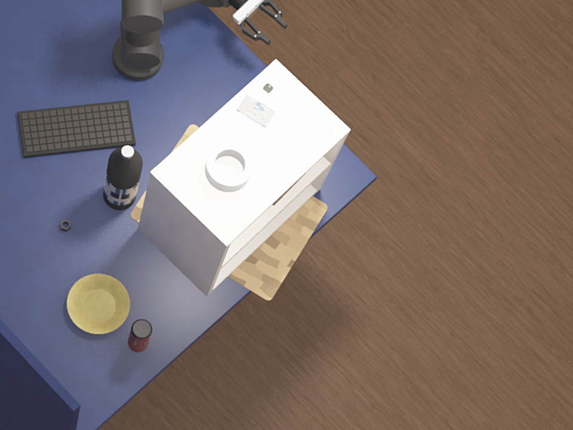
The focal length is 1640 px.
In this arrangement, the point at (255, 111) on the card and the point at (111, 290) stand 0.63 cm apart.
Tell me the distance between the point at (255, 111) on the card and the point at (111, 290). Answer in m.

I think there's been a mix-up: it looks like 0.63 metres, not 0.63 cm.

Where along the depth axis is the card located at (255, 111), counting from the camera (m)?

approx. 4.05 metres

